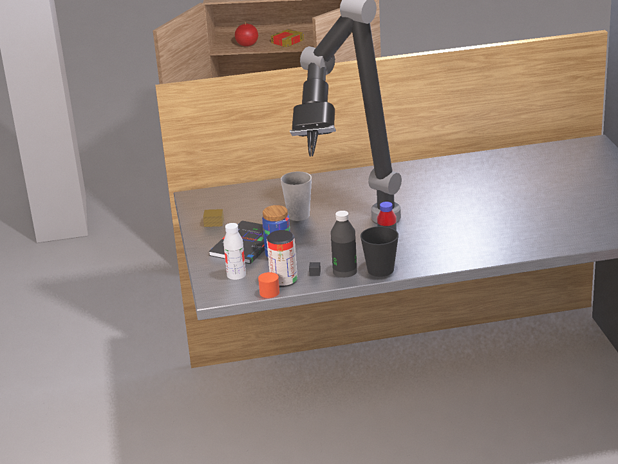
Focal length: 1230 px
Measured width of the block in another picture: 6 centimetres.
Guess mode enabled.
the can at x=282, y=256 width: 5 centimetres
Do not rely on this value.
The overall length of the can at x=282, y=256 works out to 13 centimetres.
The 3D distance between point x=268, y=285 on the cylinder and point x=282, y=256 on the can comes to 8 centimetres.
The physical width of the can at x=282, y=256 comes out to 6 centimetres.
